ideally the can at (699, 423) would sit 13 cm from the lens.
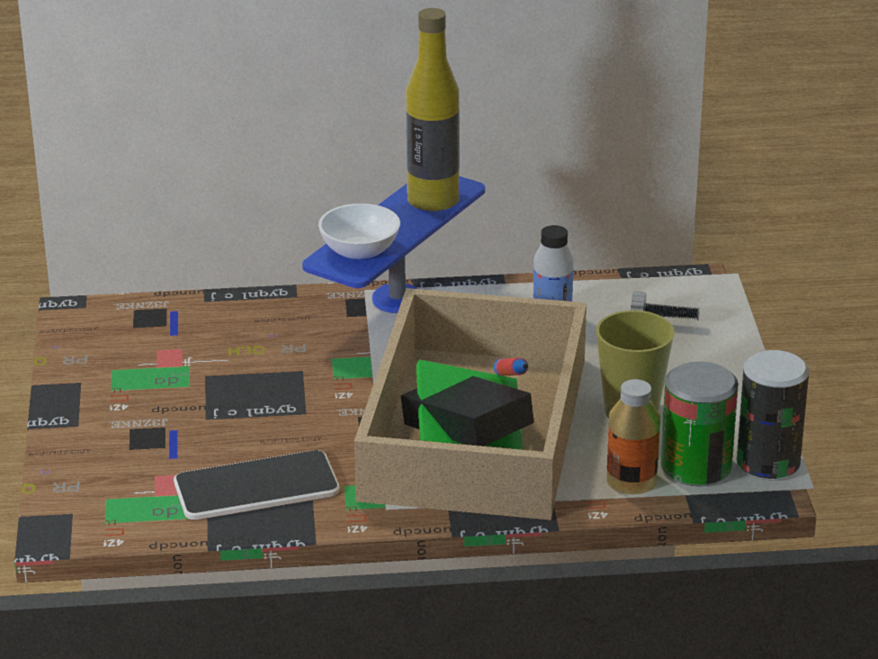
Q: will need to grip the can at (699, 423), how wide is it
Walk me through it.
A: Depth: about 244.4 cm
Edges: (663, 421), (734, 426)
Size in the image = sqrt((734 - 663)^2 + (426 - 421)^2) = 71 px
Focal length: about 2410 px
Physical size = depth * size in the image / focal length = 244.4 * 71 / 2410 = 7.2 cm
